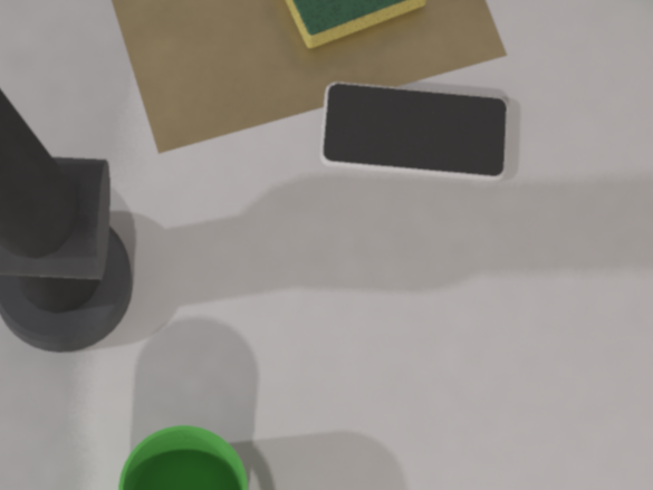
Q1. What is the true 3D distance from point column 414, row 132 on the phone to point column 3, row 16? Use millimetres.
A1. 336 millimeters

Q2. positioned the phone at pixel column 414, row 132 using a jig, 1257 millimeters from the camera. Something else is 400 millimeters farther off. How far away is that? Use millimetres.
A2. 1657 millimeters

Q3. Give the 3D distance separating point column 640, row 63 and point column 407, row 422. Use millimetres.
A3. 345 millimeters

